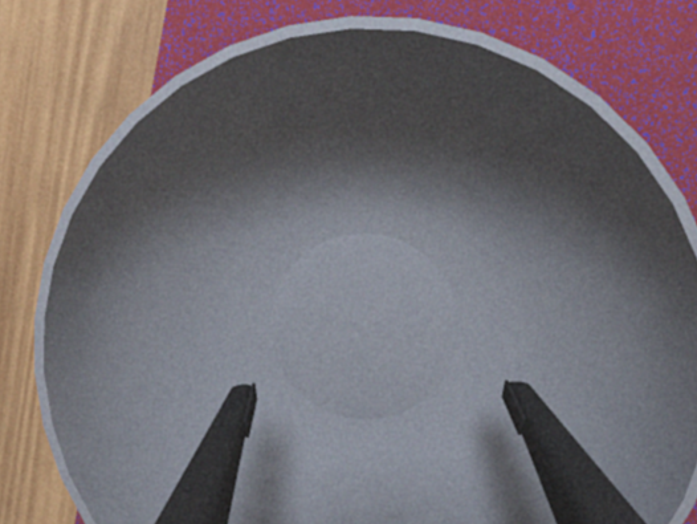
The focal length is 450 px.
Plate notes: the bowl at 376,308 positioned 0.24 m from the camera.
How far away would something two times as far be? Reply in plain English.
Going by the figure you gave, it's 0.48 m.
